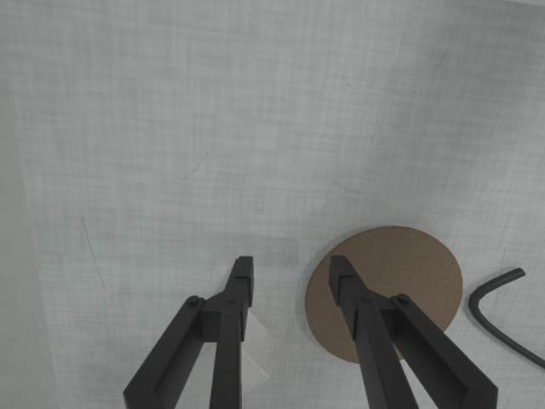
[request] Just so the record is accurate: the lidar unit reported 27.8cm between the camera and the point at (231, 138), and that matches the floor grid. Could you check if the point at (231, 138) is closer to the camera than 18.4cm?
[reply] nope
